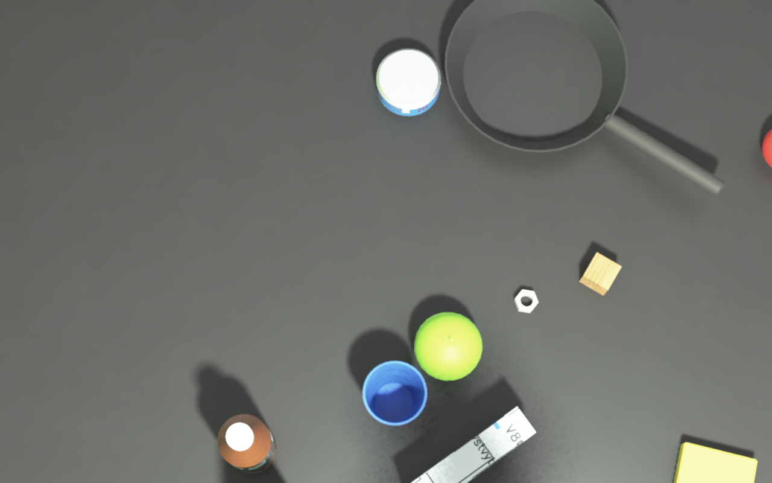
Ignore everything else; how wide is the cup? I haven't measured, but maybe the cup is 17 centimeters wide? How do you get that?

Distance from the camera: about 157.5 cm
Edge pixels: (362, 393), (426, 393)
Size in pixels = 426 - 362 = 64 px
Focal length: about 1310 px
Actual size = distance from the camera * size in pixels / focal length = 157.5 * 64 / 1310 = 7.7 cm
